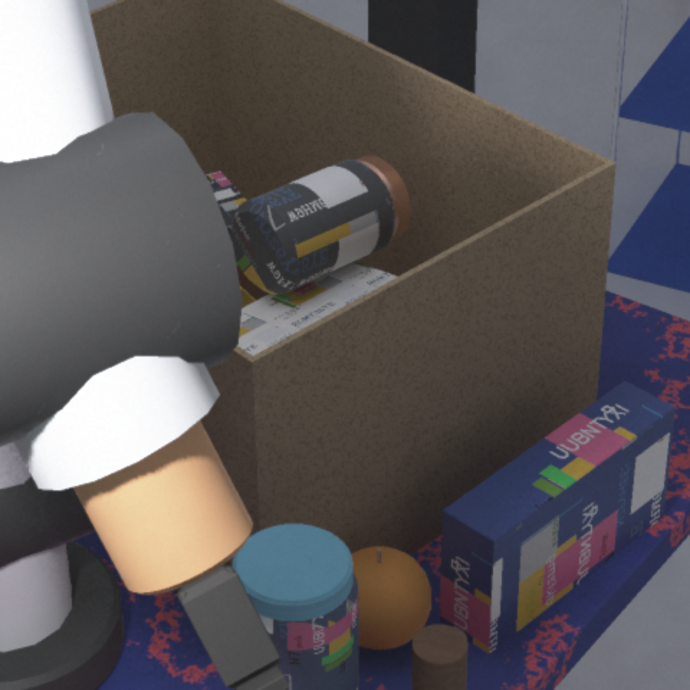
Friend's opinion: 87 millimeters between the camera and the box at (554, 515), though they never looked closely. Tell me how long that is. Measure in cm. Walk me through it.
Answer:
Depth ≈ 124.9 cm
Opposite edges: (440, 602), (675, 418)
Apparent size = sqrt((675 - 440)^2 + (602 - 418)^2) = 298 px
Focal length ≈ 2010 px
Actual size = depth * apparent size / focal length = 124.9 * 298 / 2010 = 18.5 cm
